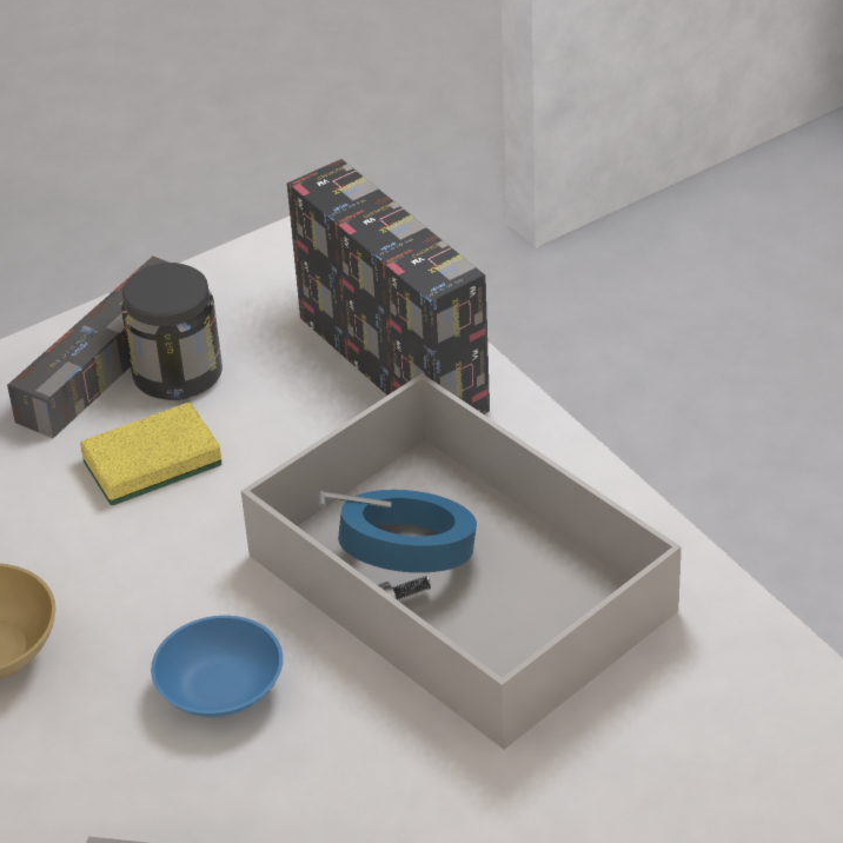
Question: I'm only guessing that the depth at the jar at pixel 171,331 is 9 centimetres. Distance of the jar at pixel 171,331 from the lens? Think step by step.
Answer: Real span ≈ 7.8 cm
Edge pixels: (126, 338), (215, 324)
Apparent span = √((215 − 126)² + (338 − 324)²) = 90 px
Focal length ≈ 2370 px
Depth = focal length × real span / apparent span = 2370 × 7.8 / 90 = 205.4 cm
